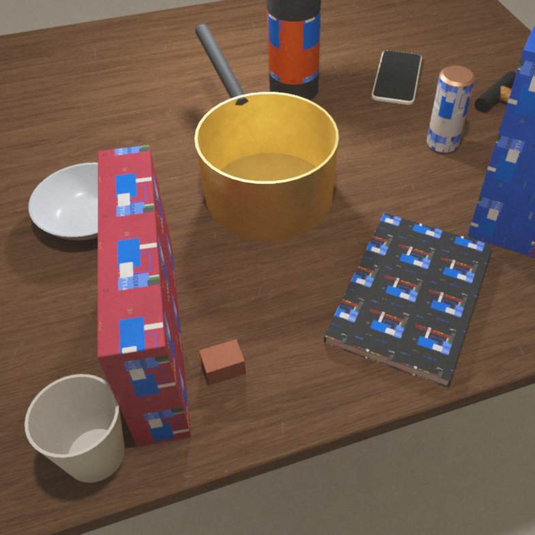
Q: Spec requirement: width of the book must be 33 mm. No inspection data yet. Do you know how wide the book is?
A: 160 mm.
